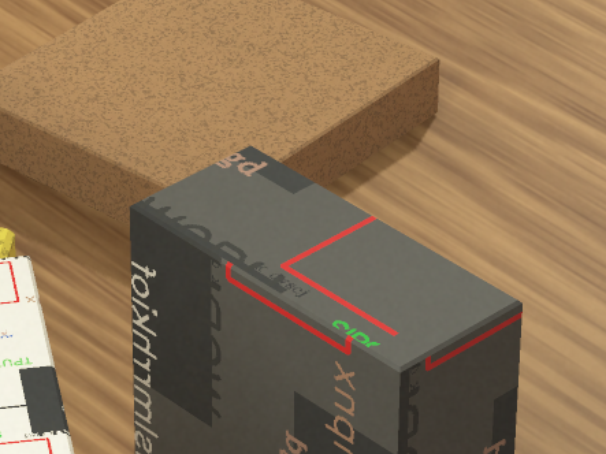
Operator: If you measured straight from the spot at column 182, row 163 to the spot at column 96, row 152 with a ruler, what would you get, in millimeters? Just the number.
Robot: 28
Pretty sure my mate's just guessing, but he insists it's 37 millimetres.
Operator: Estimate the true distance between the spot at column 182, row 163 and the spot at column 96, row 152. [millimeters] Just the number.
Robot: 28
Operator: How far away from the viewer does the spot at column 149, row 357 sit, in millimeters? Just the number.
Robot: 817
